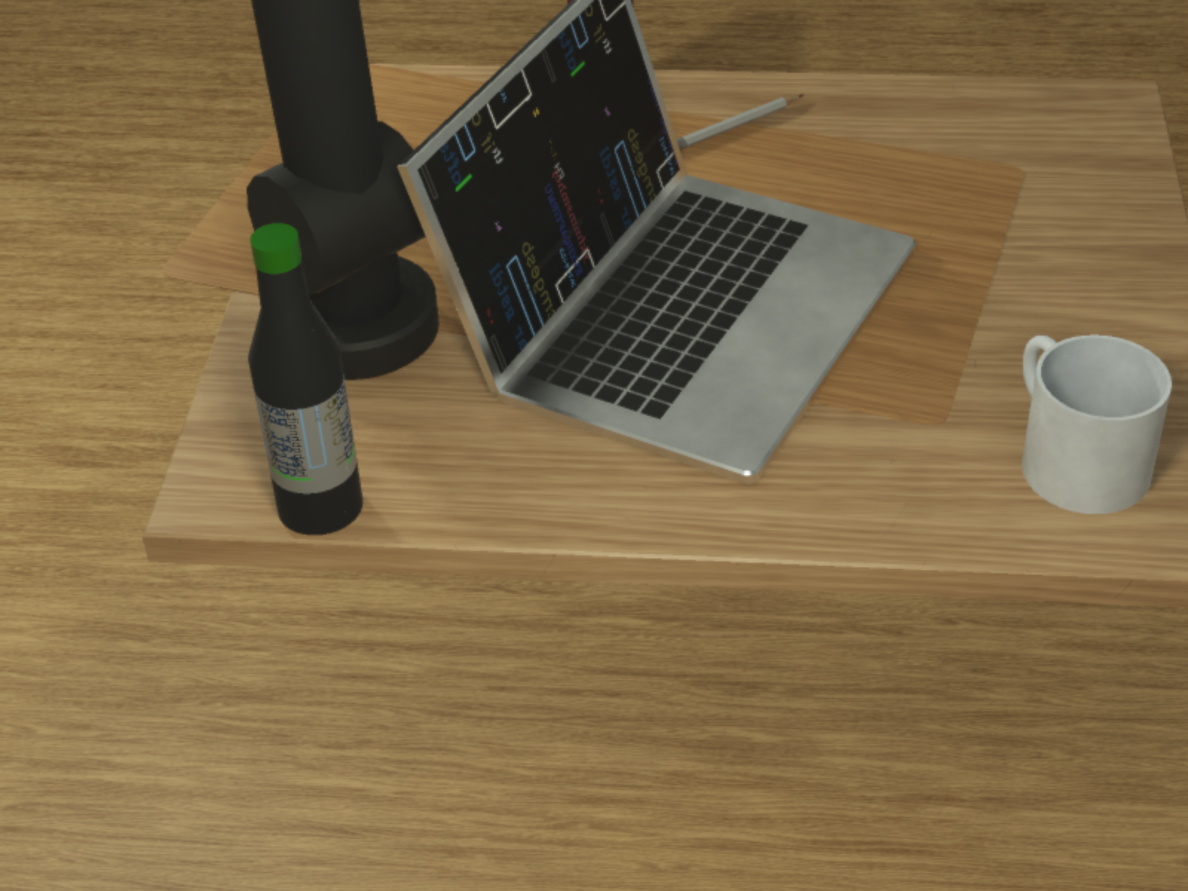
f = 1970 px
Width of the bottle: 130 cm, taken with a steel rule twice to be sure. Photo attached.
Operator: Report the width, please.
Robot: That 130 cm doesn't fit this picture. I'd estimate 6 cm.
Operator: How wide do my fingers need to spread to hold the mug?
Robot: About 9 cm.
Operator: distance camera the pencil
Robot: Roughly 171 cm from the viewpoint.
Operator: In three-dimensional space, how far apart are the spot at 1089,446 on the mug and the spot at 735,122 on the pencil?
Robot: 53 cm or so.
